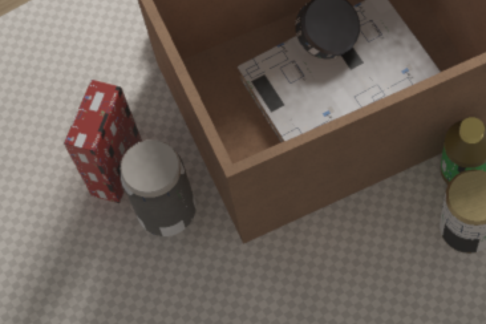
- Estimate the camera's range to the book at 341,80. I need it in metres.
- Approx. 1.58 m.
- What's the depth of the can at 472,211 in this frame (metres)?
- Approx. 1.41 m.
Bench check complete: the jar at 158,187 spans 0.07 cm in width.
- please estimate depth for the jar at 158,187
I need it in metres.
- Approx. 1.38 m.
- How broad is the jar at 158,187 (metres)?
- I think there's been a mix-up: it looks like 0.07 m, not 0.07 cm.
